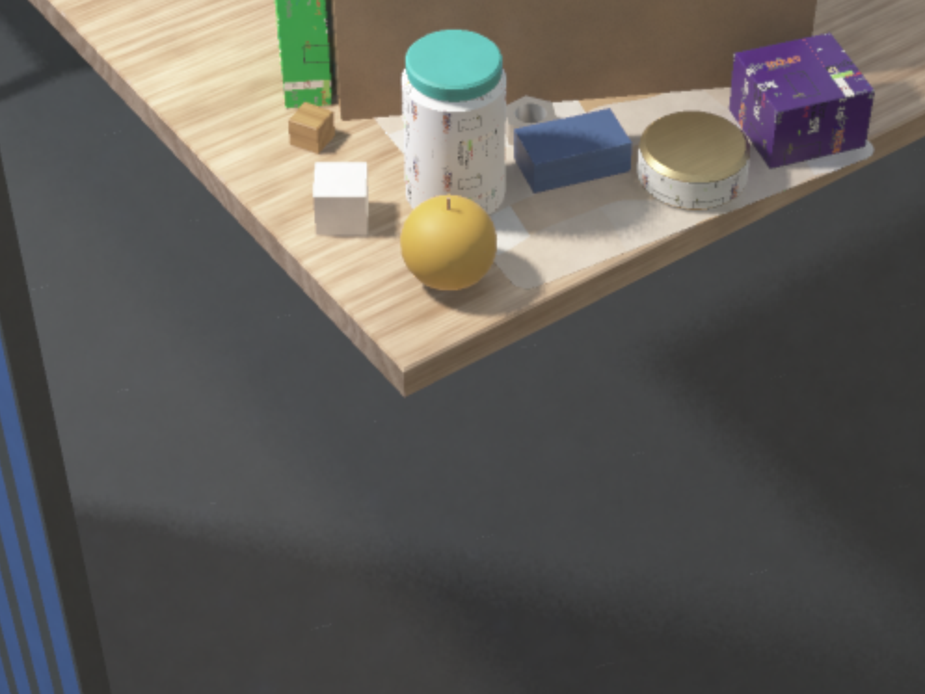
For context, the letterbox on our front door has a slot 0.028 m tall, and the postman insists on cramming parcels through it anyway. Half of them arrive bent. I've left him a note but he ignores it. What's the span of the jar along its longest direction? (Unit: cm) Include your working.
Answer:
Distance from the camera ≈ 156.2 cm
Edges: (454, 30), (454, 194)
Span in pixels = 194 - 30 = 164 px
Focal length ≈ 2130 px
Physical span = distance from the camera · span in pixels / focal length = 156.2 · 164 / 2130 = 12.0 cm
